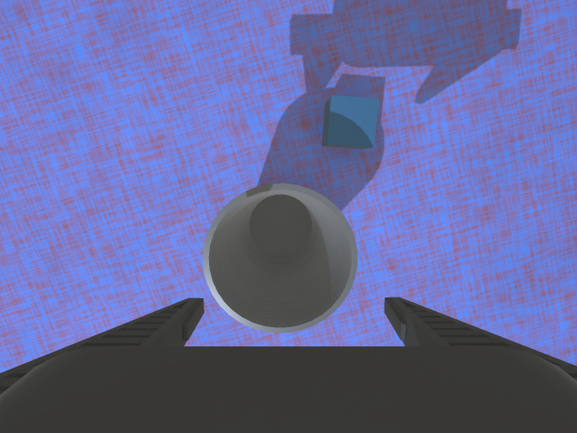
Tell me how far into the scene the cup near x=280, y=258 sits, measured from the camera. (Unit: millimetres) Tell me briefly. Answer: 258 millimeters or so.
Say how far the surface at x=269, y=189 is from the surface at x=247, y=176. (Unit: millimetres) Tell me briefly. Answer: Looks like 98 millimeters.
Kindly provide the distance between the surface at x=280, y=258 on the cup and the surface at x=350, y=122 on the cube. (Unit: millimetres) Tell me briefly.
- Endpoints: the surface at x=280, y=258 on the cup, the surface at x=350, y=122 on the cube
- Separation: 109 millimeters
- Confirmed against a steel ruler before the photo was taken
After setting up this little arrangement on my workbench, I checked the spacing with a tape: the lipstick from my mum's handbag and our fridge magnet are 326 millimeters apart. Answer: I'll go with the given 109 millimeters.
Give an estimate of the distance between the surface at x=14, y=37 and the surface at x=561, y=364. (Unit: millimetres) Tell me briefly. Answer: 333 millimeters
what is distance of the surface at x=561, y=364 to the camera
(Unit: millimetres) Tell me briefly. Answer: 69 millimeters.
